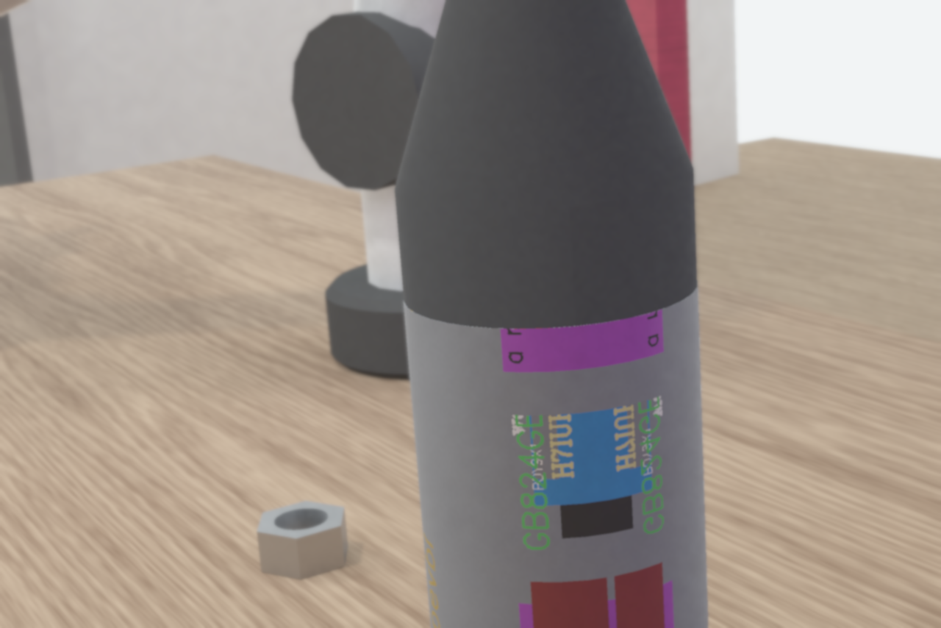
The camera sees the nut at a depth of 446 mm.
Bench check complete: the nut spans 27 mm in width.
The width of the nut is 27 mm.
